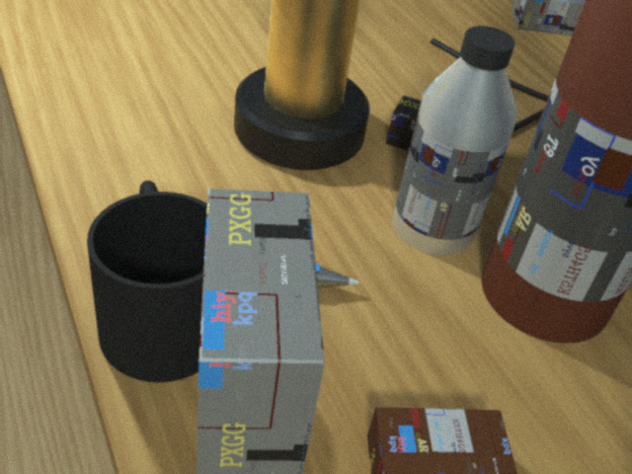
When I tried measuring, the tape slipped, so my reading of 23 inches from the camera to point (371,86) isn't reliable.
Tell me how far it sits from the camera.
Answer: Seen from the camera, point (371,86) lies at a depth of 27 inches.
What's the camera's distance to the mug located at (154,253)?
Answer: The range from the camera to the mug located at (154,253) is 18 inches.
